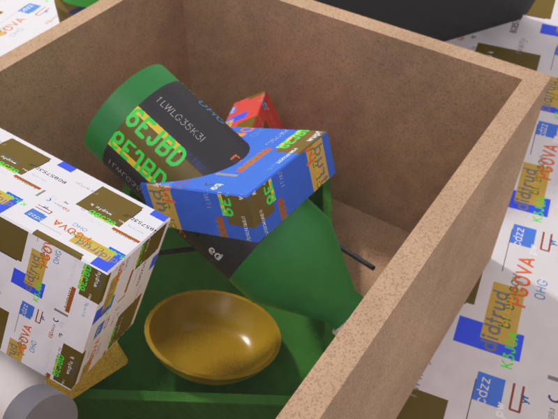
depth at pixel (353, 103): 50.3 centimetres
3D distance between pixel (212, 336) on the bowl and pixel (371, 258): 14.3 centimetres
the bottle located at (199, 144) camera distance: 37.4 centimetres
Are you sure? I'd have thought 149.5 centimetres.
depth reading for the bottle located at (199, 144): 37.4 centimetres
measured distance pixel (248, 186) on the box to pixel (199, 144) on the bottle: 4.6 centimetres
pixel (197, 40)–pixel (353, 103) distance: 14.7 centimetres
